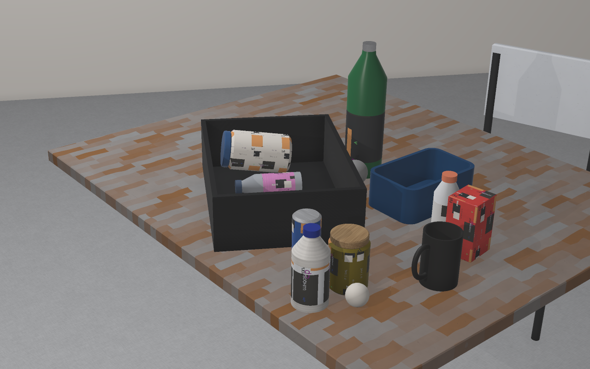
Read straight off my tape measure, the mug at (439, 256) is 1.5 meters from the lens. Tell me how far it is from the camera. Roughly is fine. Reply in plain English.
The mug at (439, 256) sits 1.5 meters from the camera.
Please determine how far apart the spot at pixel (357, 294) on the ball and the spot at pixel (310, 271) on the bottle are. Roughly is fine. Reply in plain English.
Measured in 3D, the distance from the spot at pixel (357, 294) on the ball to the spot at pixel (310, 271) on the bottle is 0.1 meters.
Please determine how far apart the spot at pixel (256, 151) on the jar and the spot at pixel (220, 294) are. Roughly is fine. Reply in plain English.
Going straight from the spot at pixel (256, 151) on the jar to the spot at pixel (220, 294) covers 1.3 meters.
